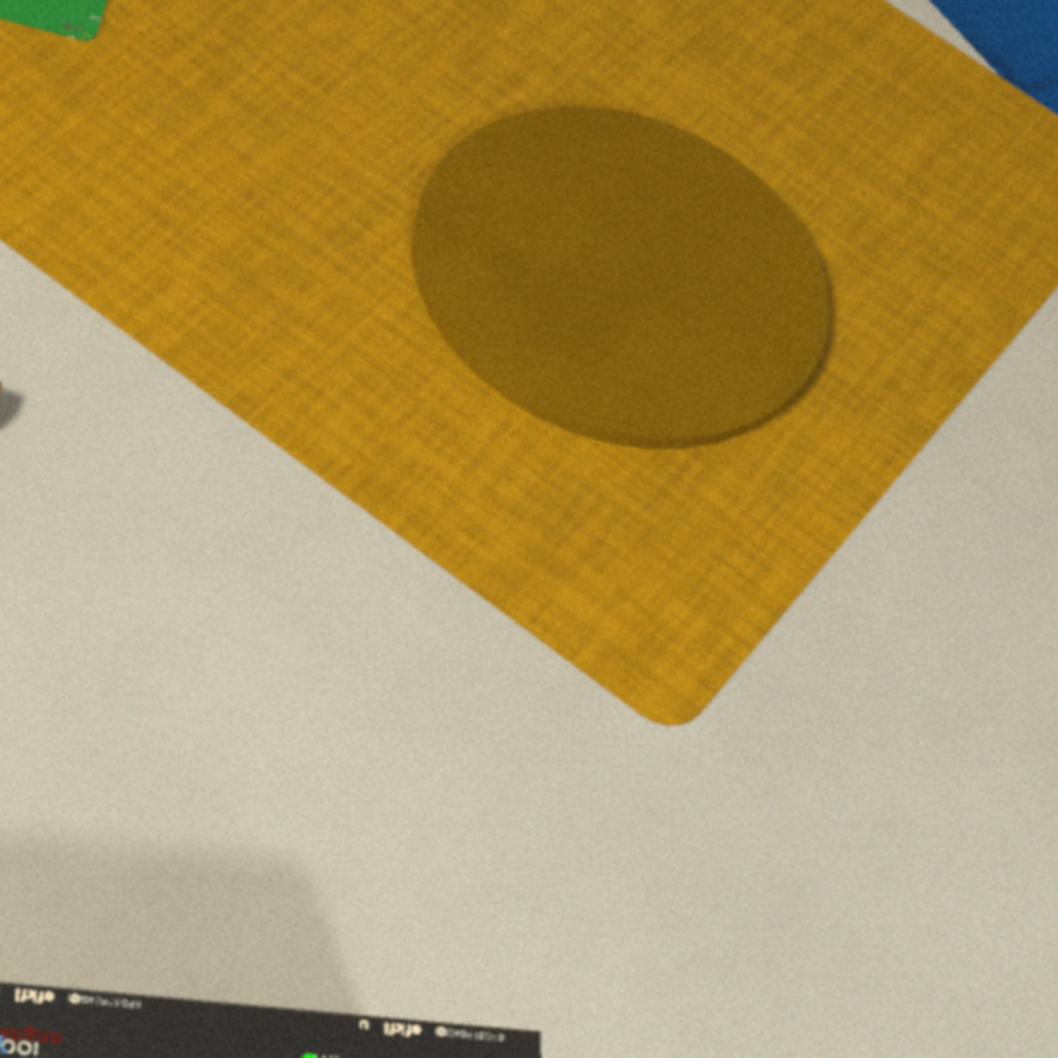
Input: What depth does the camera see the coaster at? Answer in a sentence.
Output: The camera is separated from the coaster by 28.4 inches.
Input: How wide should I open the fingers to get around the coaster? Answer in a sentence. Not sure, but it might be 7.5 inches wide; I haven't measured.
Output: The coaster measures 3.8 inches across.
